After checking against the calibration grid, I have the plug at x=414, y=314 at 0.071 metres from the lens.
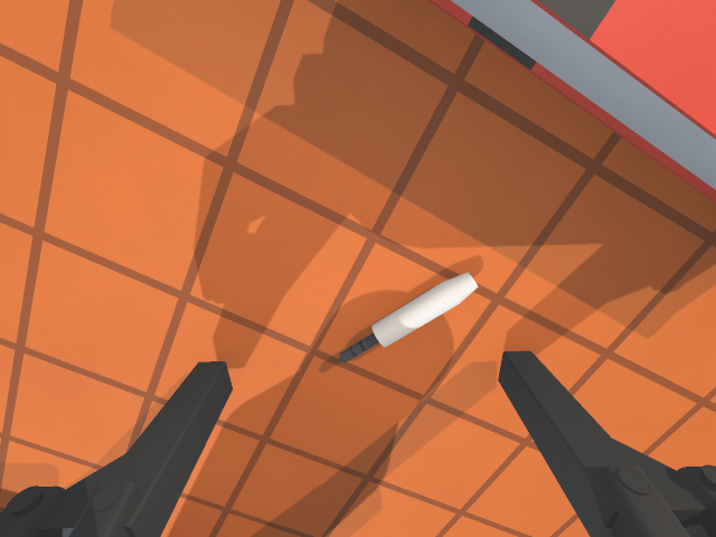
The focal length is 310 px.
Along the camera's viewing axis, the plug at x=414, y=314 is 0.071 metres out.
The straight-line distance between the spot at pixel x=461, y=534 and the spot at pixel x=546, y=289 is 0.092 metres.
